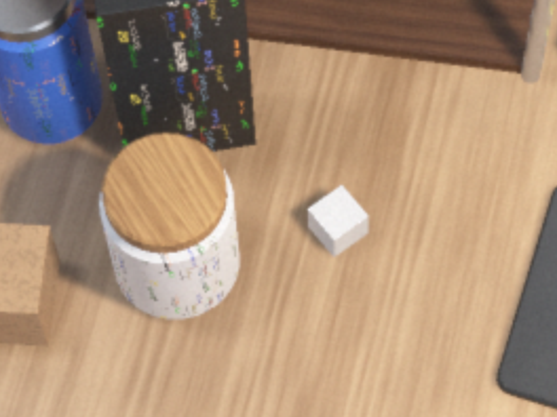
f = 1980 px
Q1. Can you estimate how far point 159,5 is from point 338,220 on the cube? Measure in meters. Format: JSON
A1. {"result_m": 0.202}

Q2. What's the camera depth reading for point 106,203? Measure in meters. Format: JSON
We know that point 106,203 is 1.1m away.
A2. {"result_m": 1.1}

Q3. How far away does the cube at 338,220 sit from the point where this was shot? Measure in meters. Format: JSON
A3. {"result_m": 1.184}

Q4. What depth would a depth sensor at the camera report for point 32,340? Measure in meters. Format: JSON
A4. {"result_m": 1.175}

